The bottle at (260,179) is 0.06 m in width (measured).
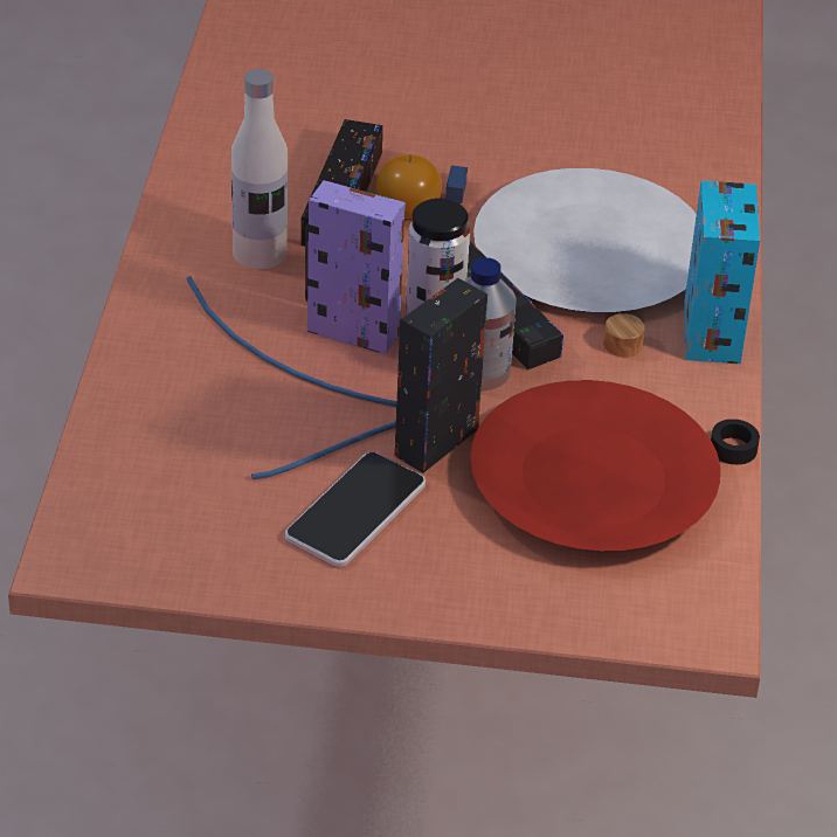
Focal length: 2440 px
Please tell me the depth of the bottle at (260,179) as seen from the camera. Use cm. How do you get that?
Physical size = 6.0 cm (from the question)
Opposite edges: (232, 168), (286, 168)
Apparent size = 286 - 232 = 54 px
Distance = focal length * physical size / apparent size = 2440 * 6.0 / 54 = 271.1 cm
